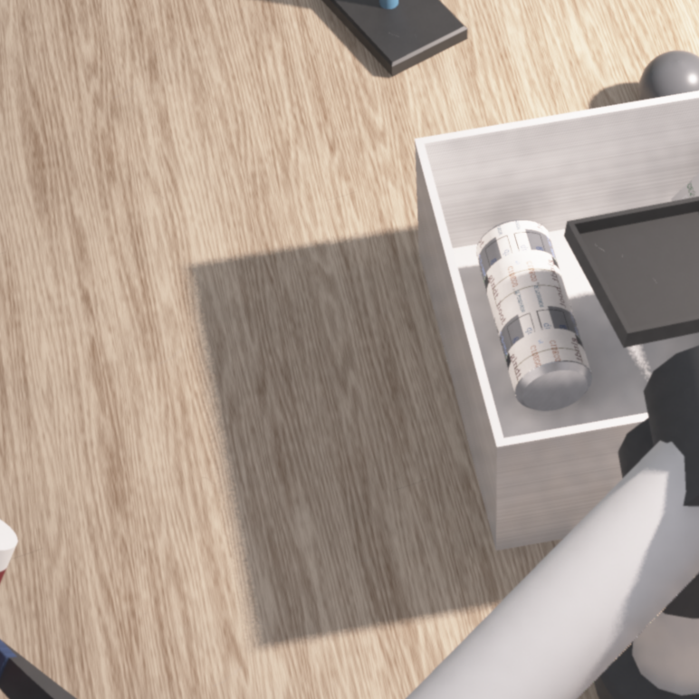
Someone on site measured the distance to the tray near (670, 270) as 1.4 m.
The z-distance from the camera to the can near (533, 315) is 1.4 m.
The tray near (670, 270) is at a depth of 1.4 m.
